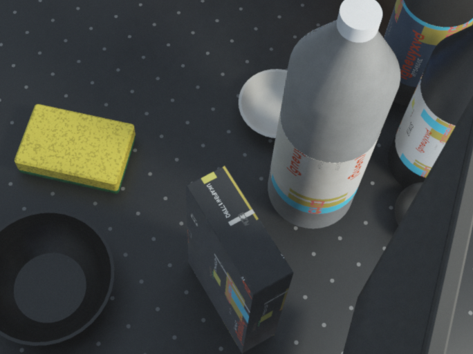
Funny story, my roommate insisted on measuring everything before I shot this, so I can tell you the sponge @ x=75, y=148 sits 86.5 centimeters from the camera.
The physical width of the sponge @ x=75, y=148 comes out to 7.2 centimeters.
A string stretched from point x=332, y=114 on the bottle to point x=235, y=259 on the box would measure 13.2 centimeters.
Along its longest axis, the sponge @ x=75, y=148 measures 11 centimeters.
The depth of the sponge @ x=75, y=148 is 86.5 centimeters.
